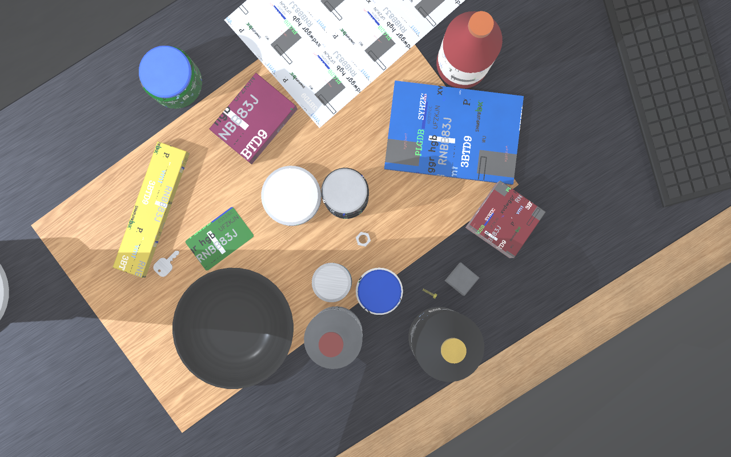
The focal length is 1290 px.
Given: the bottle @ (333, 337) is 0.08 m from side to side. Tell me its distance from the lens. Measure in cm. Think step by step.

Physical size ≈ 8.0 cm (from the question)
Opposite edges: (312, 360), (356, 316)
Size in pixels = √((356 − 312)² + (360 − 316)²) = 62 px
Depth = focal length × physical size / size in pixels = 1290 × 8.0 / 62 = 166.5 cm
